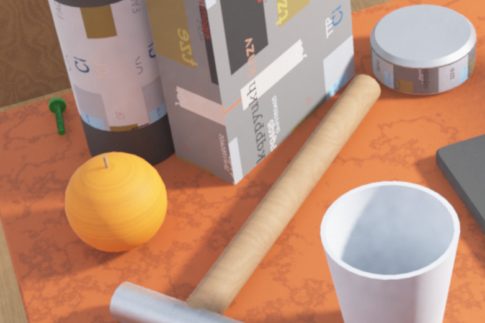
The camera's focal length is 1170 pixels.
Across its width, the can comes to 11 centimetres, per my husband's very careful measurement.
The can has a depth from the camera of 122.4 centimetres.
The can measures 11 centimetres across.
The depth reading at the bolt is 125.6 centimetres.
